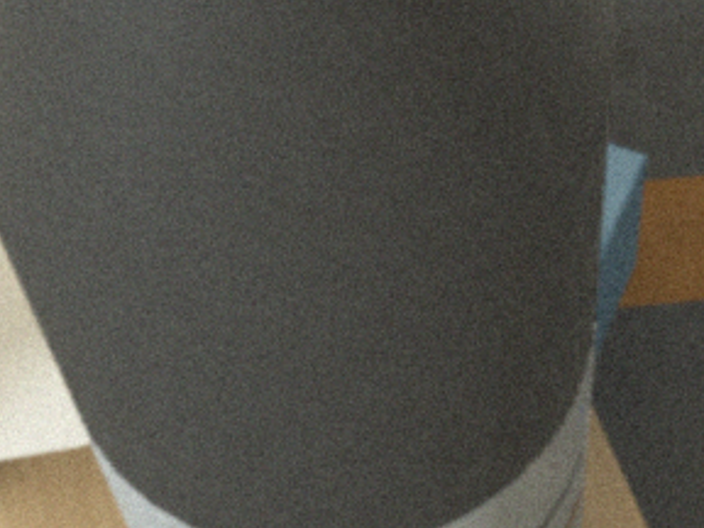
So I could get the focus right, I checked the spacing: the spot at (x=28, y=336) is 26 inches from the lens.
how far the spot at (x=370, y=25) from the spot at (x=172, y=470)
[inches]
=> 4.9 inches
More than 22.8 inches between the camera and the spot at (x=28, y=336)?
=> yes
